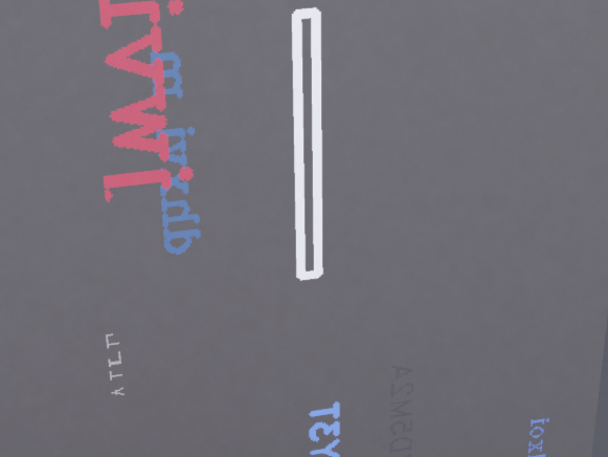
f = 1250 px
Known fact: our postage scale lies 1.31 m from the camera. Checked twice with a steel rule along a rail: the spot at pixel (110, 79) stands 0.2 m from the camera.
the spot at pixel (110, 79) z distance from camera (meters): 0.2
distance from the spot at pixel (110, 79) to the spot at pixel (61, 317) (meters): 0.04
